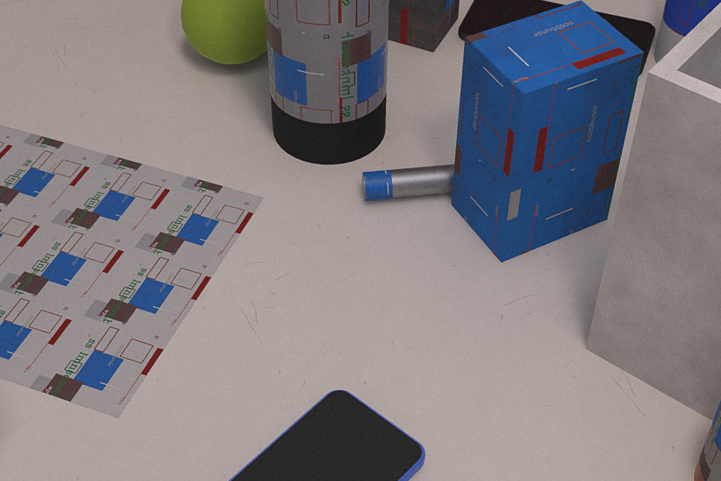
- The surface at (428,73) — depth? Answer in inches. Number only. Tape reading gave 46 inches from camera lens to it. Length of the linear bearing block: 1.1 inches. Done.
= 46
